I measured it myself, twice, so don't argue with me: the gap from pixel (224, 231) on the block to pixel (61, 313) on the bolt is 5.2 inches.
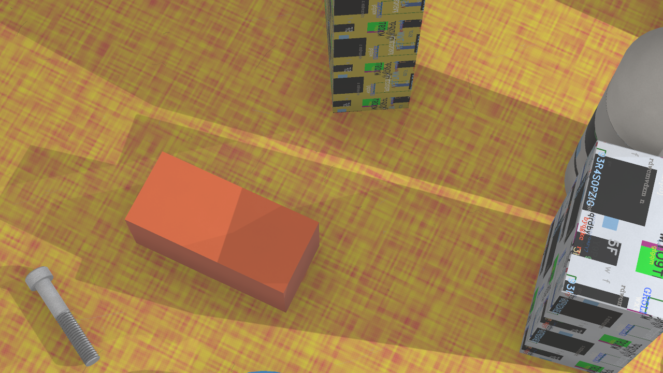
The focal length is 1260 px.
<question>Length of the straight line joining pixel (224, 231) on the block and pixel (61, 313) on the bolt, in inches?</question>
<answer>5.2 inches</answer>
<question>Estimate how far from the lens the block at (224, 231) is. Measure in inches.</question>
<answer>34.1 inches</answer>
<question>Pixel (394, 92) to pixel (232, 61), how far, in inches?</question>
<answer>5.2 inches</answer>
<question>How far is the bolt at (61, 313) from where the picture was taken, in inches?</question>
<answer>35 inches</answer>
